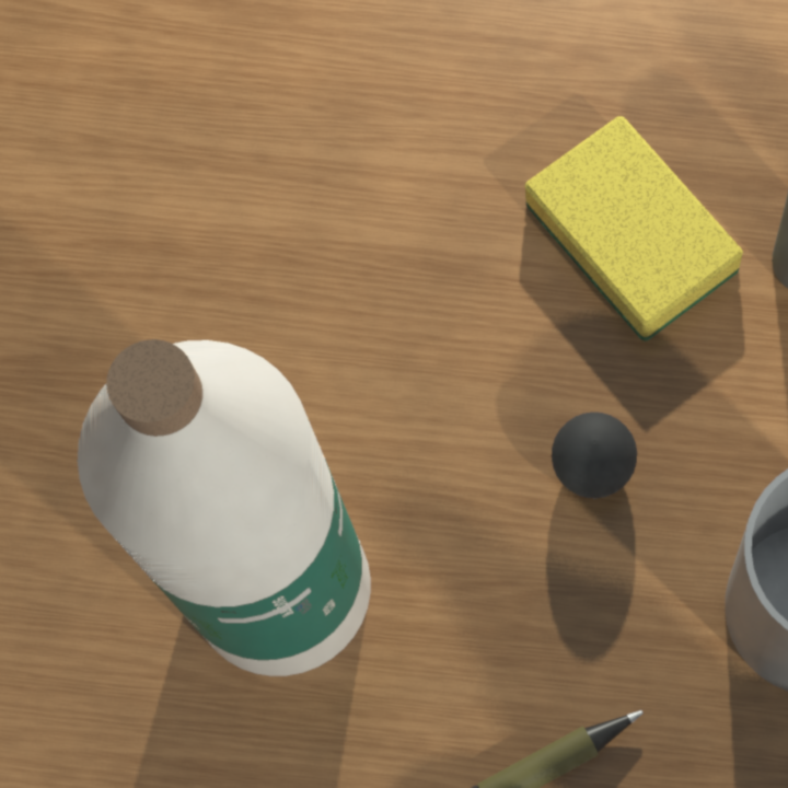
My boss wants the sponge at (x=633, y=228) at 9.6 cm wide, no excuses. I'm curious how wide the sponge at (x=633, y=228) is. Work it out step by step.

Distance ≈ 98.5 cm
Edges: (581, 271), (682, 183)
Size in the image = √((682 − 581)² + (271 − 183)²) = 134 px
Focal length ≈ 1910 px
Actual size = distance × size in the image / focal length = 98.5 × 134 / 1910 = 6.9 cm
